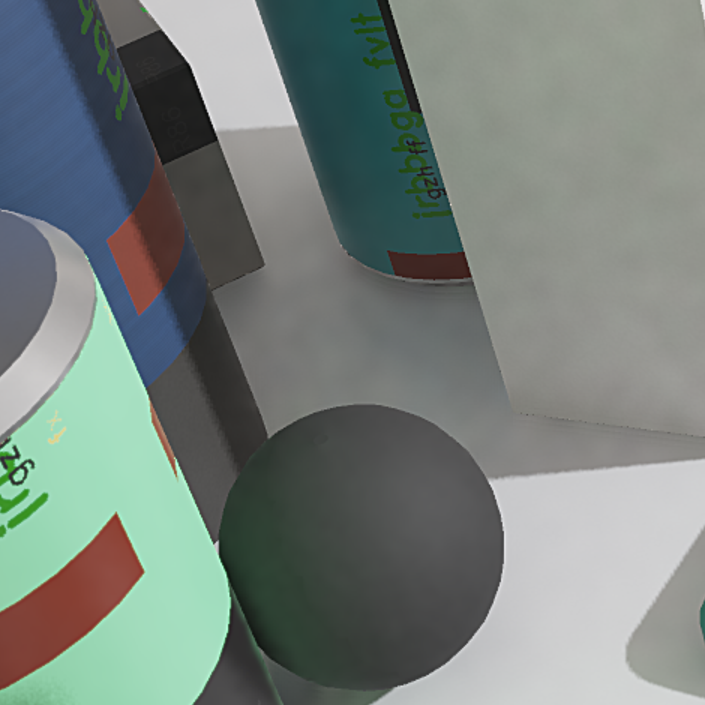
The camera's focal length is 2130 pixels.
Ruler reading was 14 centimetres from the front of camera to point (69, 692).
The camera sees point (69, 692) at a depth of 14 centimetres.
